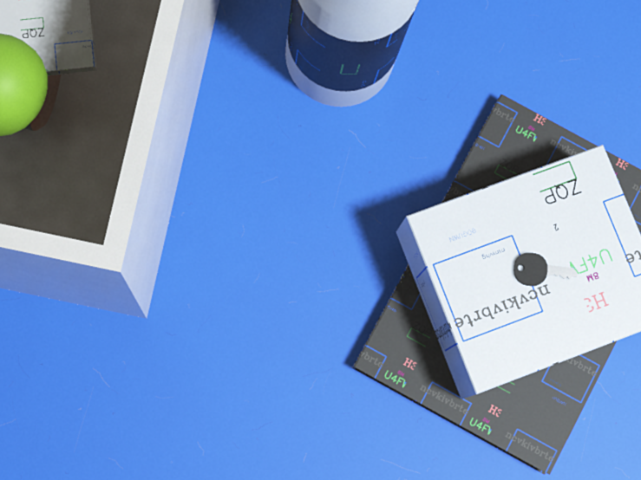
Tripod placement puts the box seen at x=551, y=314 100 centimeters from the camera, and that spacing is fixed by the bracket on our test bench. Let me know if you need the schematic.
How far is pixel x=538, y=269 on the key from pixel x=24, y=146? Roughly 40 centimeters.
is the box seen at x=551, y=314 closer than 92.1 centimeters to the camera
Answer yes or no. No.
